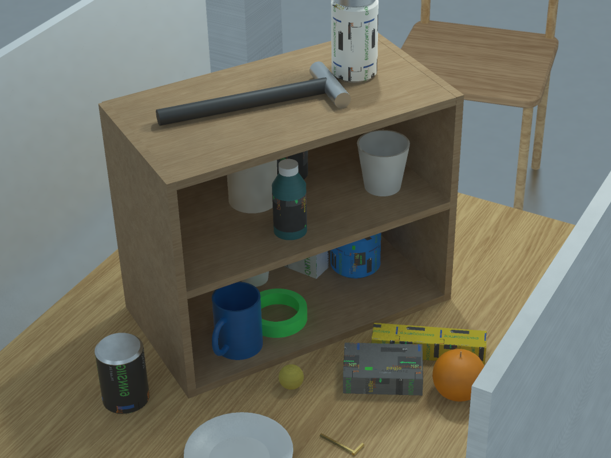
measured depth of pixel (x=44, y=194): 2.14m
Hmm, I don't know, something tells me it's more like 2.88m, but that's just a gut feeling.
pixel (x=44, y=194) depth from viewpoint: 2.14m
